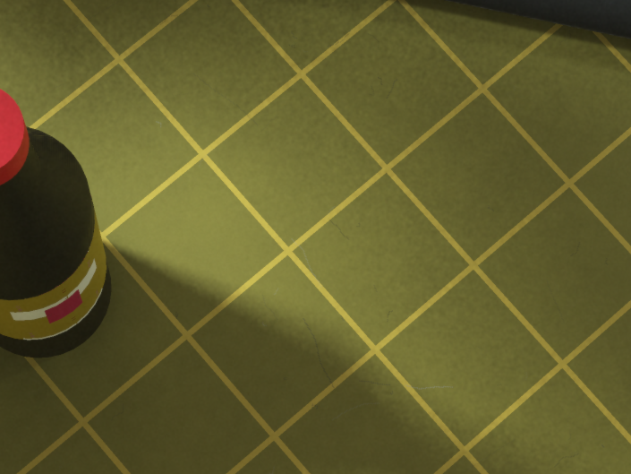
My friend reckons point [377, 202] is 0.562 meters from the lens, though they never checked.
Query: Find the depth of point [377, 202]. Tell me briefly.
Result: Point [377, 202] sits about 0.875 meters away.
